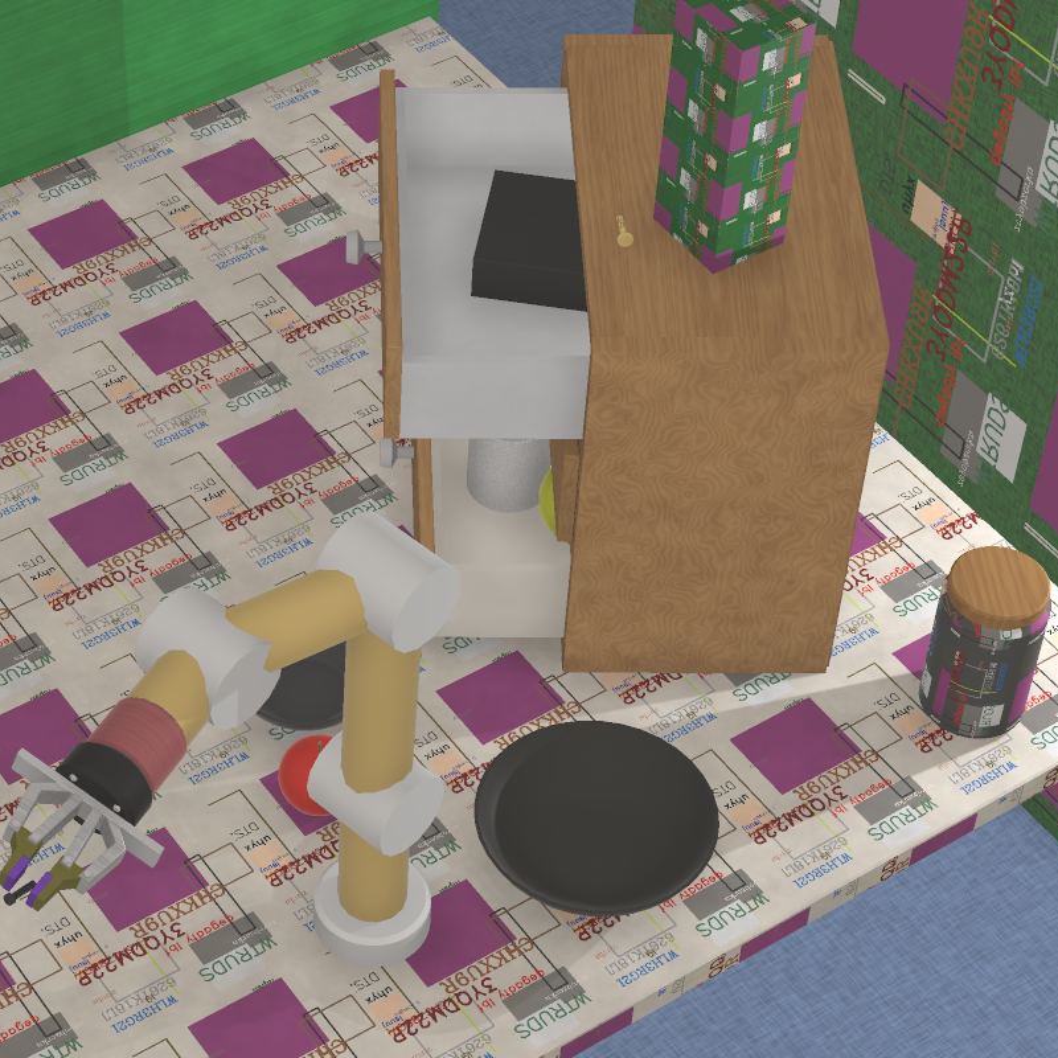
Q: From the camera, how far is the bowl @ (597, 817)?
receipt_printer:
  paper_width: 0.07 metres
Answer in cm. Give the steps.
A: True size ≈ 18.6 cm
Edge pixels: (475, 818), (718, 818)
Apparent size = 718 - 475 = 243 px
Focal length ≈ 3070 px
Distance = focal length * true size / apparent size = 3070 * 18.6 / 243 = 235.0 cm
